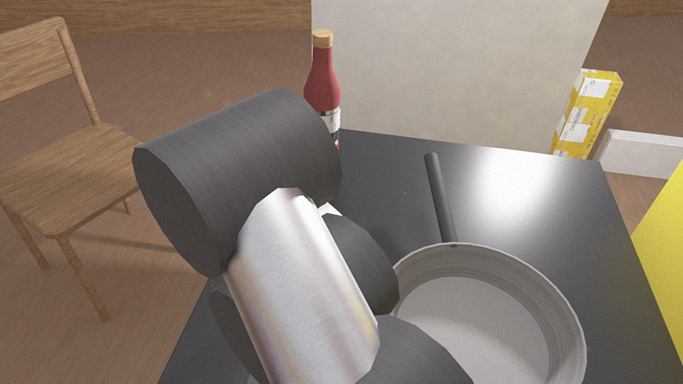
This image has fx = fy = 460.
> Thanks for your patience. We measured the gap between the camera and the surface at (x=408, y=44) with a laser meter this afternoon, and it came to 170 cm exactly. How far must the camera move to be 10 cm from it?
That comes to 160 cm.
